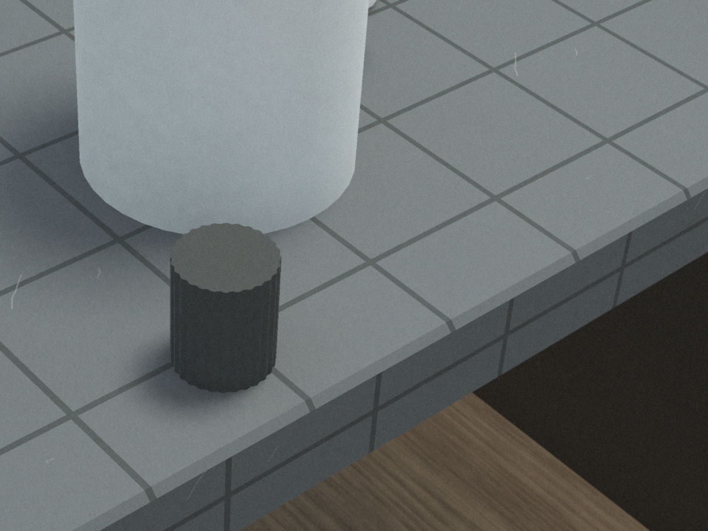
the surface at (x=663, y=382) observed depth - 122.5 cm
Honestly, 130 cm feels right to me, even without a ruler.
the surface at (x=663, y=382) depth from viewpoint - 122.5 cm
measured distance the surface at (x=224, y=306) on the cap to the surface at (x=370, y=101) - 12.9 cm
